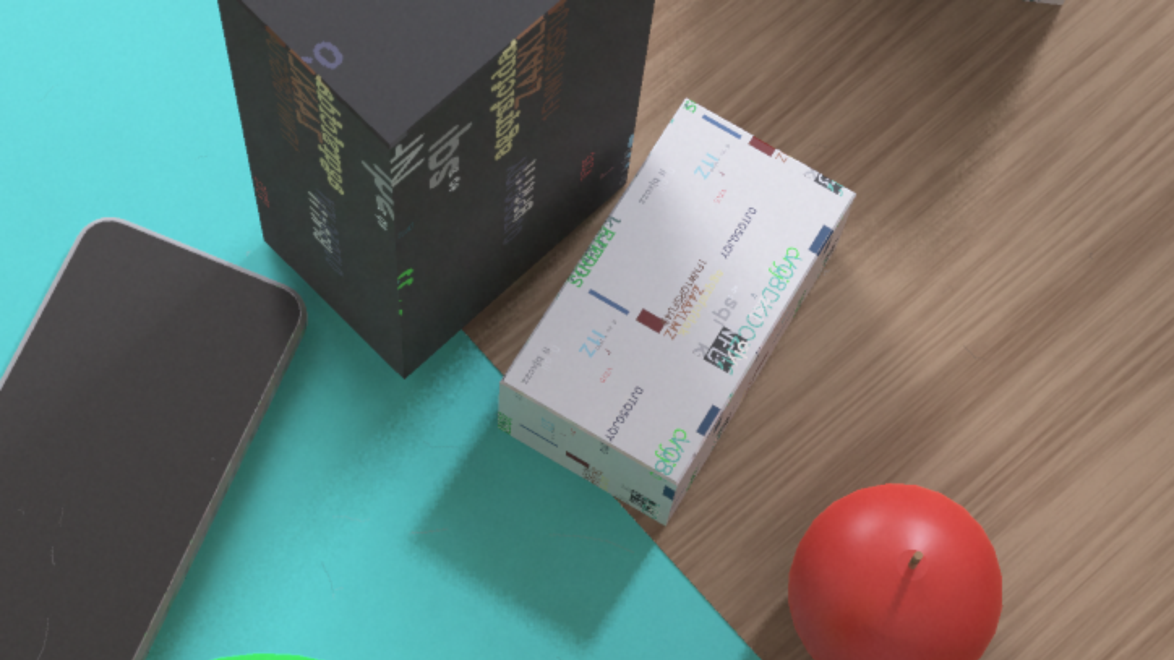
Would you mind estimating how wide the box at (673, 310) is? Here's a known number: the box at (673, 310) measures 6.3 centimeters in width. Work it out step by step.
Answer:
Real size = 6.3 cm, as given
There's nothing to calculate: the width is 6.3 cm.
